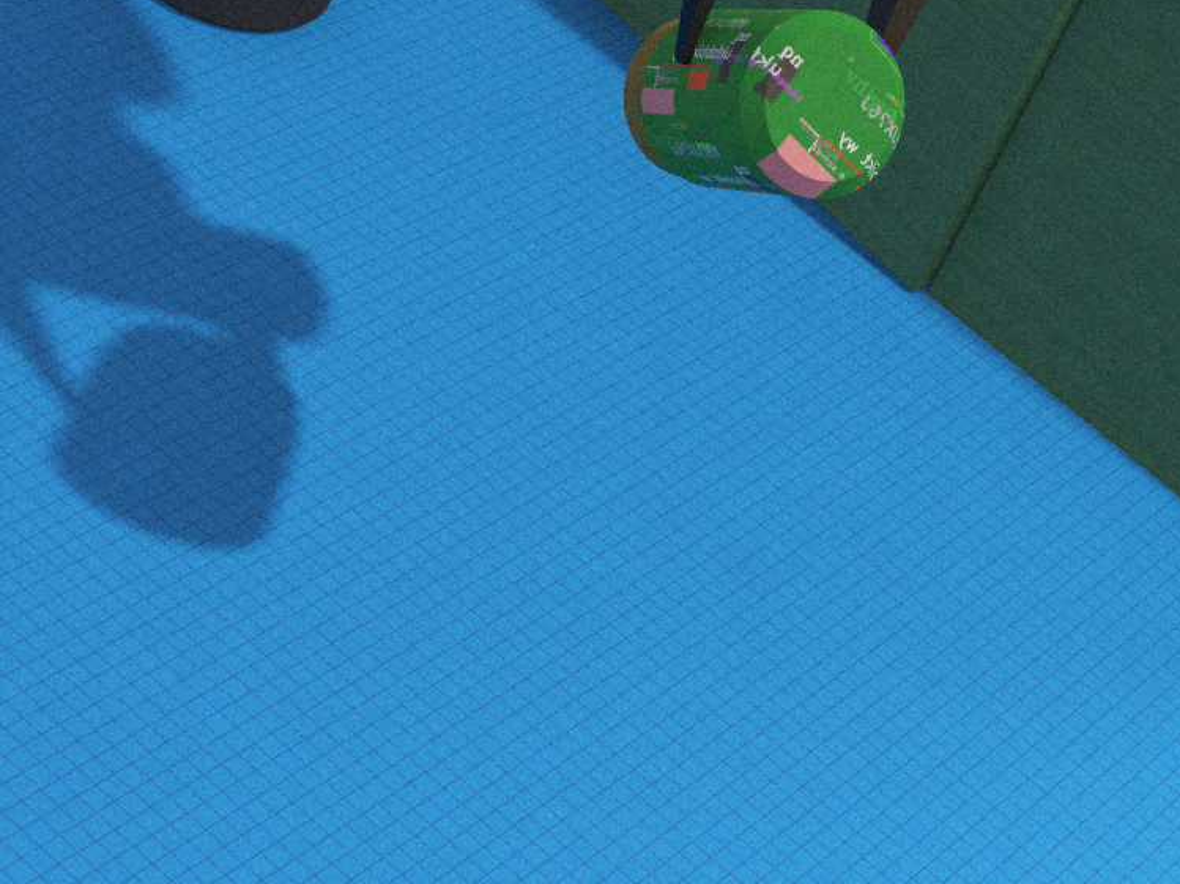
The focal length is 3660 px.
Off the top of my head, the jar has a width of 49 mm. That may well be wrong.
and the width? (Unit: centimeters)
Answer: It's about 6 centimetres across.
